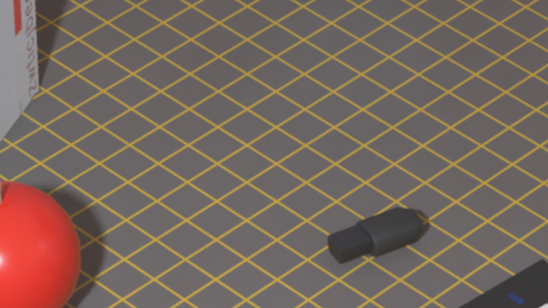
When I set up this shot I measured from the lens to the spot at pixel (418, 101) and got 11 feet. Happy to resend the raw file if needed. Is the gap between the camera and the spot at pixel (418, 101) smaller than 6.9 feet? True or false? false
